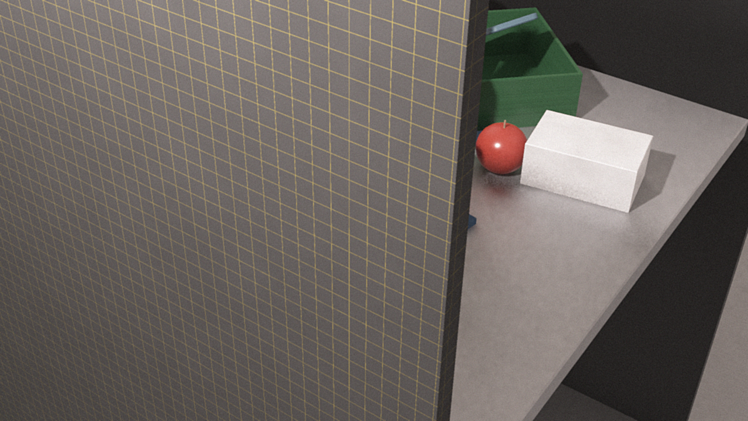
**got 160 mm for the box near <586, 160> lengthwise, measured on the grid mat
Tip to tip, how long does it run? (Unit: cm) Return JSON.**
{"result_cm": 16}

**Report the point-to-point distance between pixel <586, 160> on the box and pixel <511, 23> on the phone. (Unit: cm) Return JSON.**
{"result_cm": 25.1}

